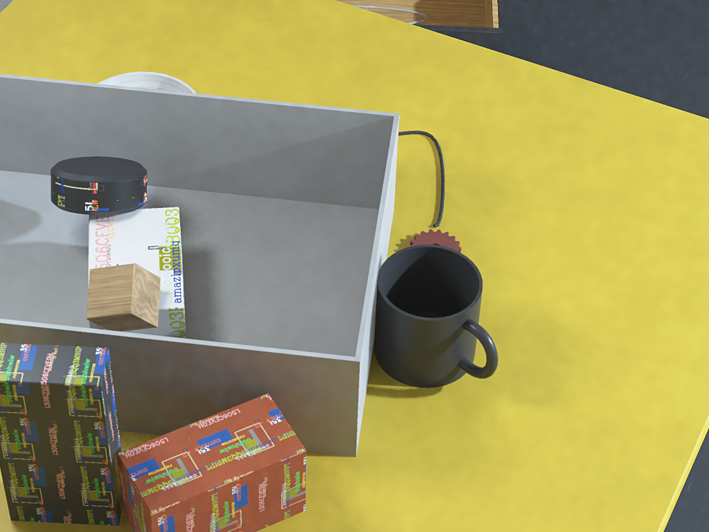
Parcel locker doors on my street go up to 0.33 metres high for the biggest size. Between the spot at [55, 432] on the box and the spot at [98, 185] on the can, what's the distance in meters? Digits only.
0.28

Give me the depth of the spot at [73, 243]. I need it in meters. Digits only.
1.54

